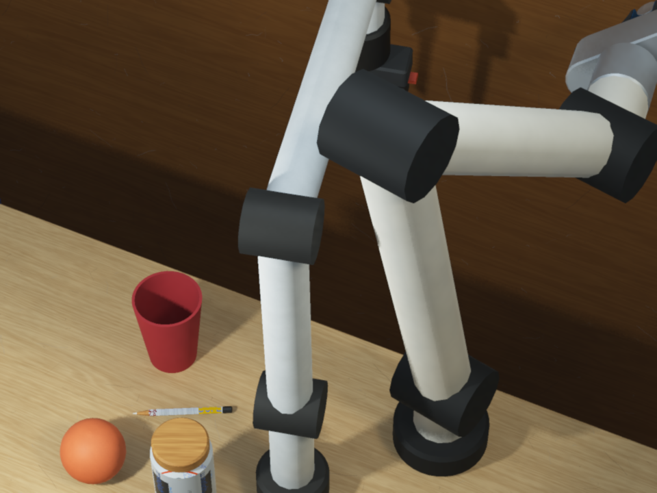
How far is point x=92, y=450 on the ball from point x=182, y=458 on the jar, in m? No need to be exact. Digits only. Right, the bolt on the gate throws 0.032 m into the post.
0.1
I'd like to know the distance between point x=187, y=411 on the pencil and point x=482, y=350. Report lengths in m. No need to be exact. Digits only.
0.6
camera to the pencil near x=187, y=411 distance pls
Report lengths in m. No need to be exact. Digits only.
1.9
